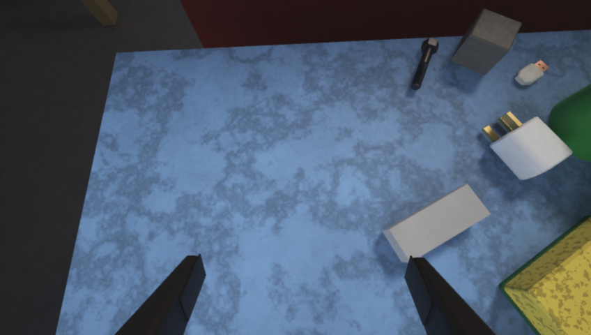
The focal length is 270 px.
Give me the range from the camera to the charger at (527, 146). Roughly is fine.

23 cm

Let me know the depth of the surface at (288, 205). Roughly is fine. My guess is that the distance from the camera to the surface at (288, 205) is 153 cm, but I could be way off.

26 cm

